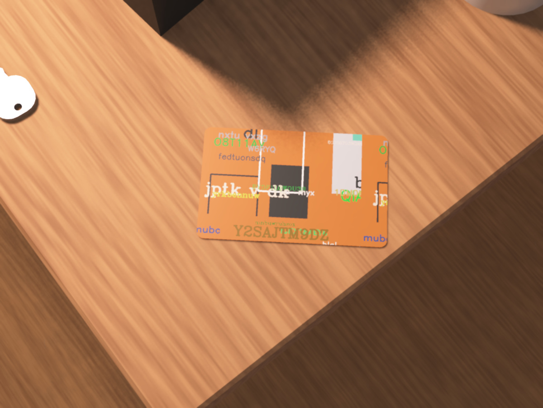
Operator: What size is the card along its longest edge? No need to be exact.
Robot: 3 inches
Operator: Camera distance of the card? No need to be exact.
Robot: 15 inches
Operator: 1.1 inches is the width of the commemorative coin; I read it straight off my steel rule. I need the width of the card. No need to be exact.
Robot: 2 inches
